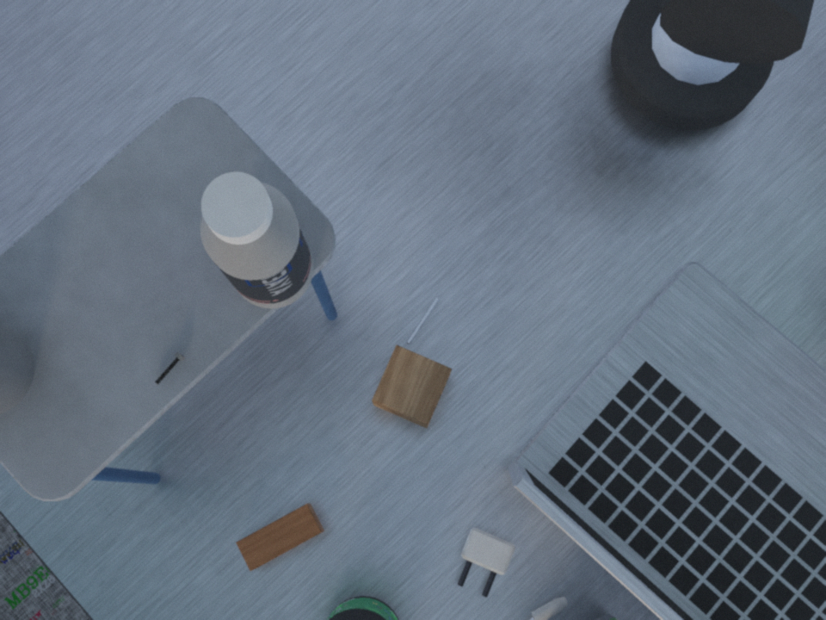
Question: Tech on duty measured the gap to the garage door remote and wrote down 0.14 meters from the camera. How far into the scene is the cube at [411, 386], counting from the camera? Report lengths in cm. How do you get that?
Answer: True size ≈ 4.3 cm
Edge pixels: (383, 374), (439, 398)
Size in pixels = √((439 − 383)² + (398 − 374)²) = 61 px
Focal length ≈ 1060 px
Distance from the camera = focal length × true size / size in pixels = 1060 × 4.3 / 61 = 74.7 cm
